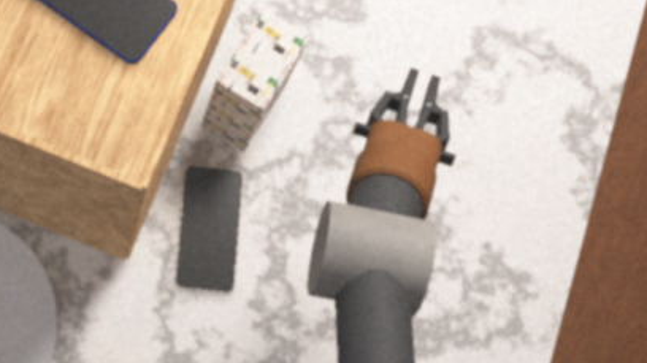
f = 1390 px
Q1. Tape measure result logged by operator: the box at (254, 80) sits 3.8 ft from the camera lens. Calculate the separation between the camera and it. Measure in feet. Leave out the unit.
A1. 3.8

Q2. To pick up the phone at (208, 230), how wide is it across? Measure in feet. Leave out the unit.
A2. 0.2

